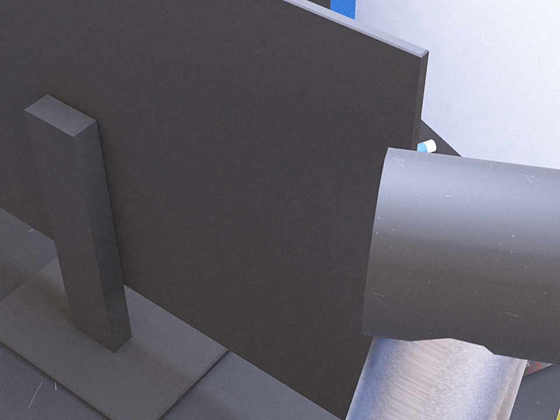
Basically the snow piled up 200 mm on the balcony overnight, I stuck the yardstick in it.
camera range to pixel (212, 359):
962 mm
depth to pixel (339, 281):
715 mm
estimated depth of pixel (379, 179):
627 mm
